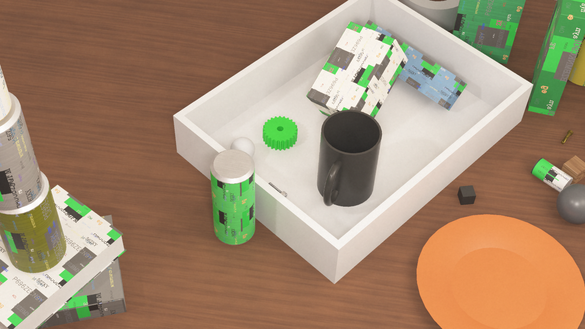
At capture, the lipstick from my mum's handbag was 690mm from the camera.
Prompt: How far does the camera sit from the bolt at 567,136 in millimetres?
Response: 1261mm.

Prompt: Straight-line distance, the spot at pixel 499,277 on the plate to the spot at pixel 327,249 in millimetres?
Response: 226mm.

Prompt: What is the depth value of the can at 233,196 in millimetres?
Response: 1048mm.

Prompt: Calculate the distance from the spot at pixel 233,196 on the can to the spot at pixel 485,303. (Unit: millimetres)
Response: 336mm.

